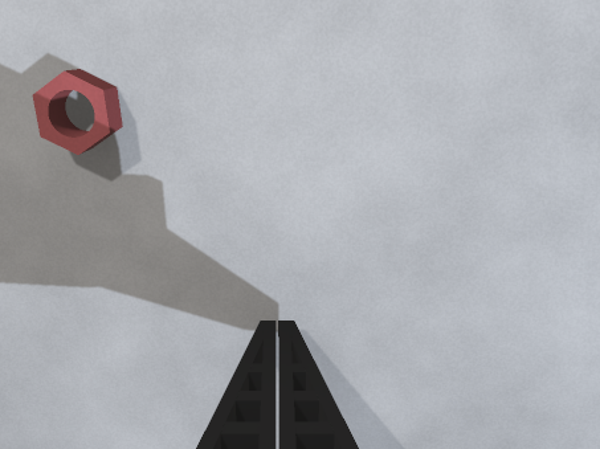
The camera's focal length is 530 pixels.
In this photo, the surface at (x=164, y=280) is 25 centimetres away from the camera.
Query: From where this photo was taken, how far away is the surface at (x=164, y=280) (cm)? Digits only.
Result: 25
